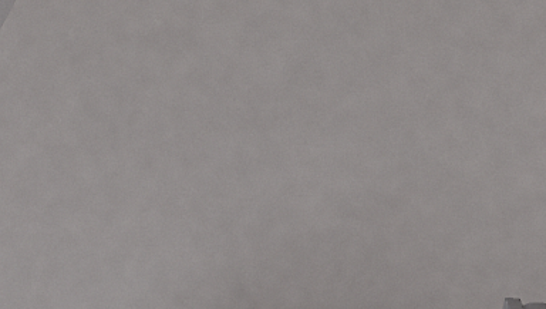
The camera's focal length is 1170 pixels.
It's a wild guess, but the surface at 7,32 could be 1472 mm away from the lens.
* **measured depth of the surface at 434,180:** 225 mm
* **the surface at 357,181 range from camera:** 227 mm
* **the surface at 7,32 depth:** 263 mm
